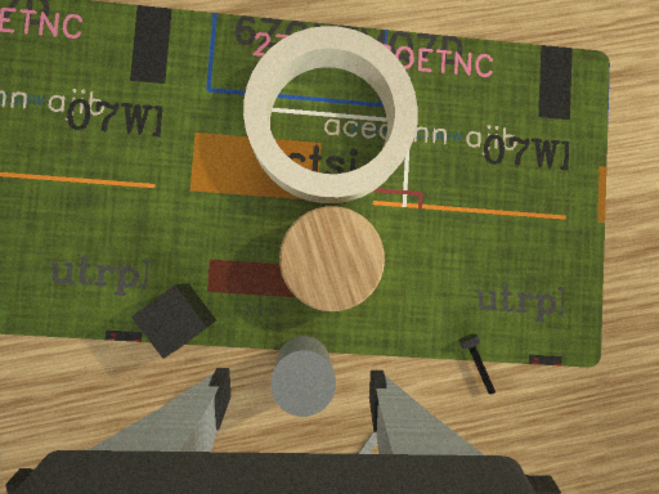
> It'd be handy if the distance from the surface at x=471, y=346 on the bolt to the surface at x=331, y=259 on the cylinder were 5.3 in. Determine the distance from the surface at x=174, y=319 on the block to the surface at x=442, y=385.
They're about 6.6 in apart.
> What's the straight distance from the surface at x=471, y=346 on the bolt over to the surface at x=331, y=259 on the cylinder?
I get 4.1 in.
